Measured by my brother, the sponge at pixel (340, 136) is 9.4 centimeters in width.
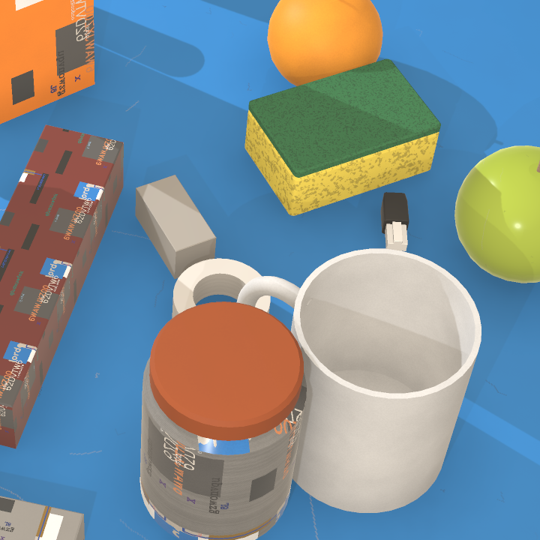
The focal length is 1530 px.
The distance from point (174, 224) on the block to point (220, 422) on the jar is 26.9 centimeters.
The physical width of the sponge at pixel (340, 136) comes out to 9.4 centimeters.
